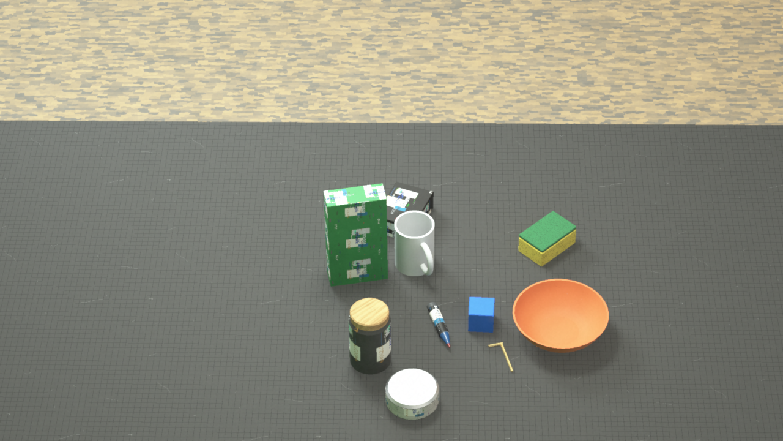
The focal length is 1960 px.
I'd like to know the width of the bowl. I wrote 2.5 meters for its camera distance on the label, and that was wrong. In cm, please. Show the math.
Distance ≈ 323.3 cm
Opposite edges: (513, 315), (608, 315)
Span in pixels = 608 − 513 = 95 px
Physical span = distance × span in pixels / focal length = 323.3 × 95 / 1960 = 15.7 cm
